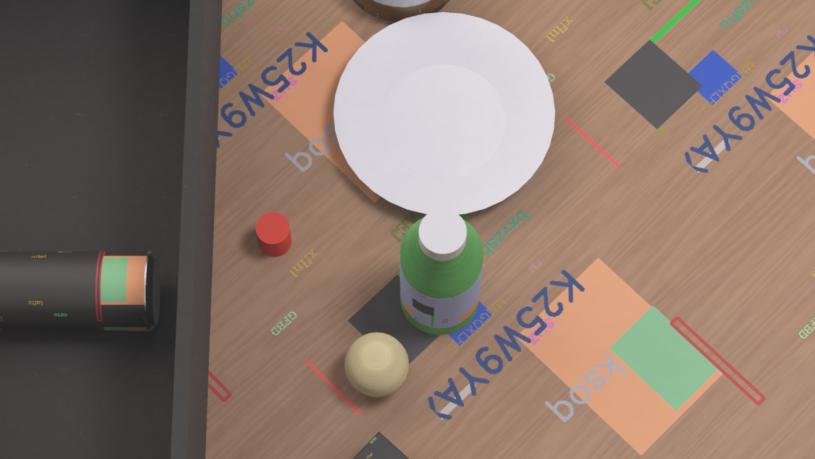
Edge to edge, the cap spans 2 centimeters.
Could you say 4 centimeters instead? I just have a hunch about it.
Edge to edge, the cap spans 2 centimeters.
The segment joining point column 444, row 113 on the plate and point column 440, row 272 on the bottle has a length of 18 centimeters.
